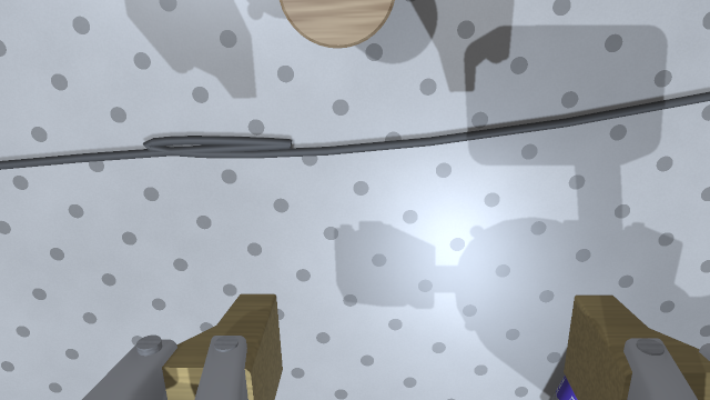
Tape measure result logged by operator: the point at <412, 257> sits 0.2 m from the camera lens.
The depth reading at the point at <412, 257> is 0.2 m.
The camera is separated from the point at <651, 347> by 0.086 m.
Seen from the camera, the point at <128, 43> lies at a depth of 0.172 m.
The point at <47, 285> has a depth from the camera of 0.208 m.
